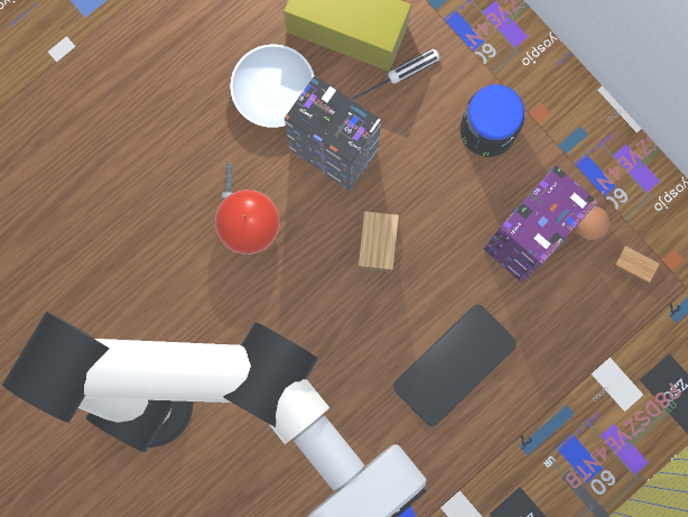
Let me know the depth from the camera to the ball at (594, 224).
1.65 metres.
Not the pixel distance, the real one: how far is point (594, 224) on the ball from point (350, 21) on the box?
0.39 metres.
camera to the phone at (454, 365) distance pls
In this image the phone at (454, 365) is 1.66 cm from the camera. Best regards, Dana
Roughly 1.66 metres. The 1.66 cm figure must have the wrong number or unit.
